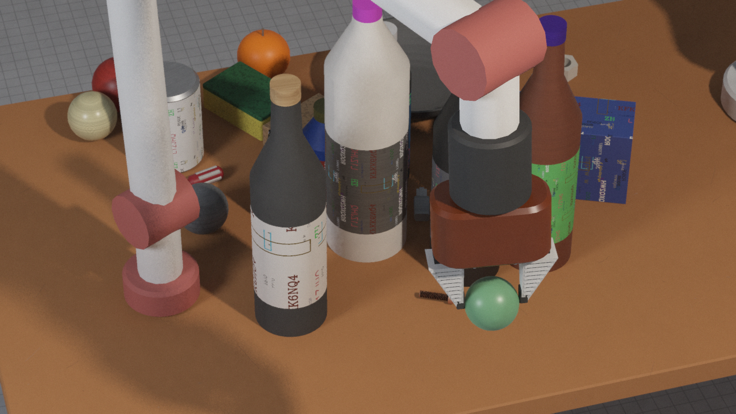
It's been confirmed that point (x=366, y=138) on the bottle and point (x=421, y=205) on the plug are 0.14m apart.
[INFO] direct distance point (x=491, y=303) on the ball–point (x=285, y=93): 0.27m
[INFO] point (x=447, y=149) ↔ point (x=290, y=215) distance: 0.13m
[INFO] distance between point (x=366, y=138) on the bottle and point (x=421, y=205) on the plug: 0.14m
